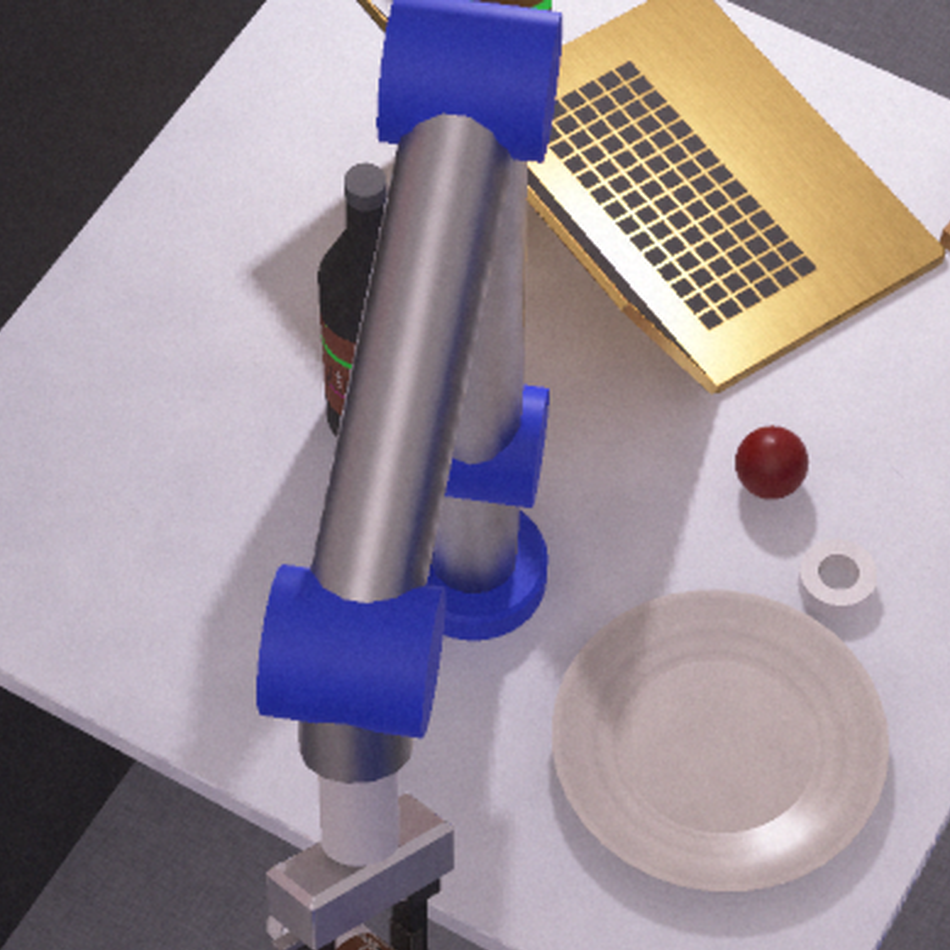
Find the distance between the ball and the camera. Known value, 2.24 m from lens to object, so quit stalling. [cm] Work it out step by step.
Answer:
Depth = 224.0 cm (your figure)
So the depth is 224.0 cm.
